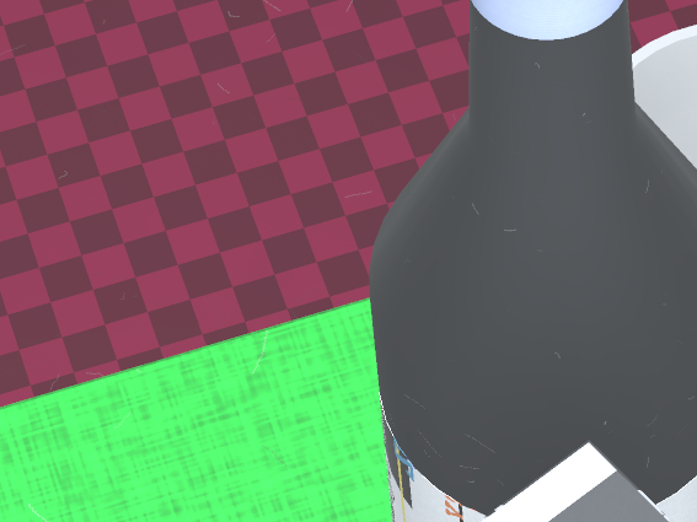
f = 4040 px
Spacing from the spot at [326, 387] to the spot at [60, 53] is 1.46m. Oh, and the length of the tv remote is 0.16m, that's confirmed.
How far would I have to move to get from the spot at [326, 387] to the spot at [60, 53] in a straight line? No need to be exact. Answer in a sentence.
I get 1.46m.
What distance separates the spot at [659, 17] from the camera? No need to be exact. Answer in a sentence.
The camera is 2.71m from the spot at [659, 17].
